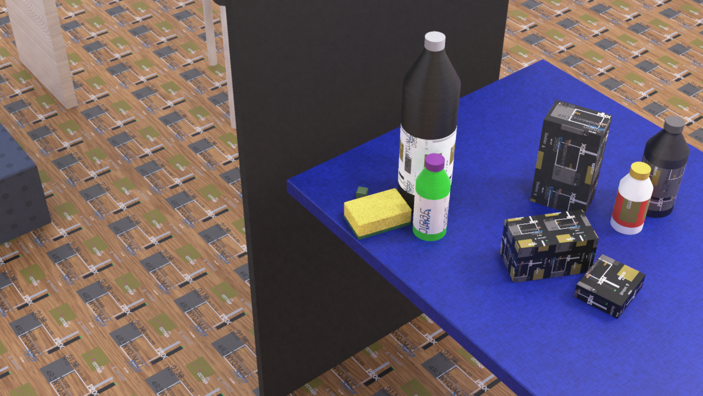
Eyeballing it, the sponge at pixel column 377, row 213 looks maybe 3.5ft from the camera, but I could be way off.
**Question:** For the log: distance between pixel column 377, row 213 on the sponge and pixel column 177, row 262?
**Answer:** 3.8ft

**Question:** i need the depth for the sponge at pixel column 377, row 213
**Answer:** 5ft

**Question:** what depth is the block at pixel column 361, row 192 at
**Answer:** 5.2ft

